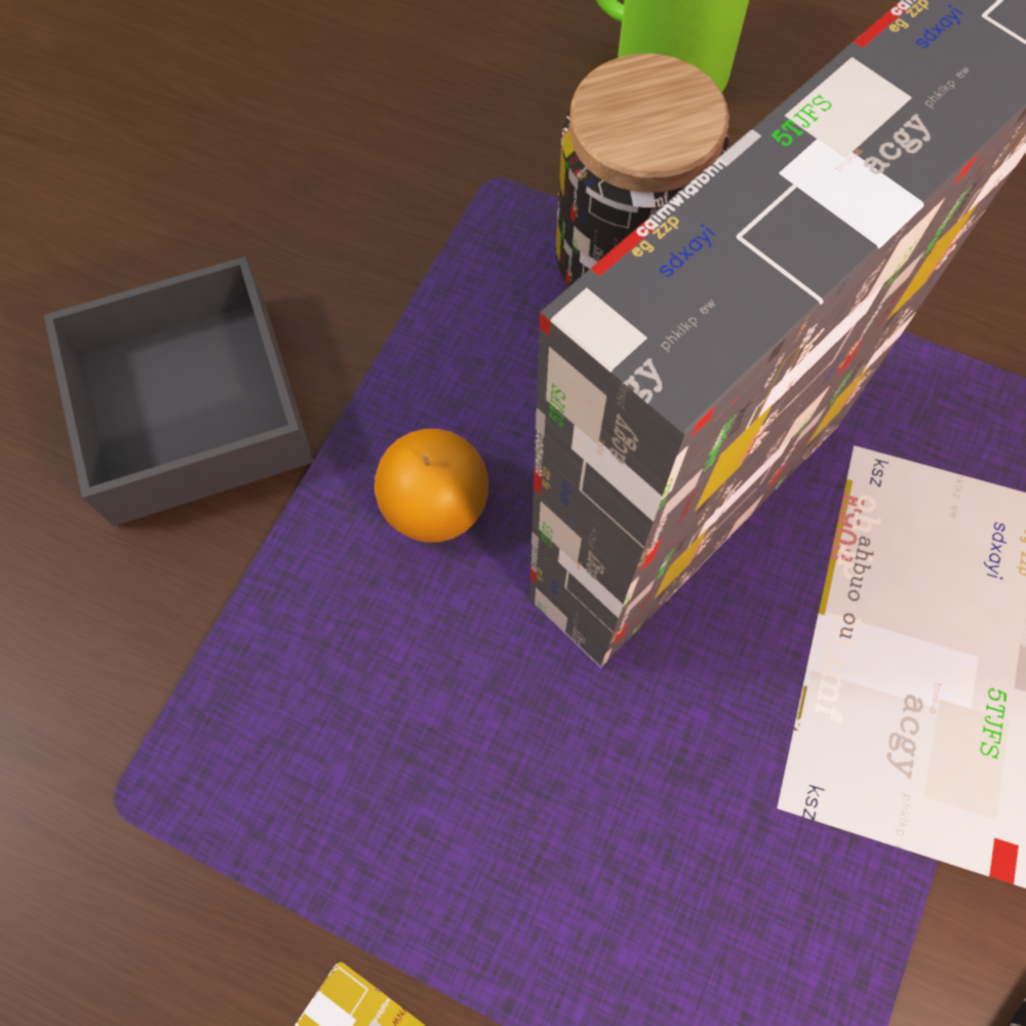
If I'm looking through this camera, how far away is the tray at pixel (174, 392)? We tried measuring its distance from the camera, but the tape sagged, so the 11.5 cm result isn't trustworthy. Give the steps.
Real span: about 11.8 cm
Edge pixels: (67, 424), (281, 358)
Apparent span = sqrt((281 - 67)^2 + (424 - 358)^2) = 224 px
Focal length: about 980 px
Depth = focal length * real span / apparent span = 980 * 11.8 / 224 = 51.6 cm
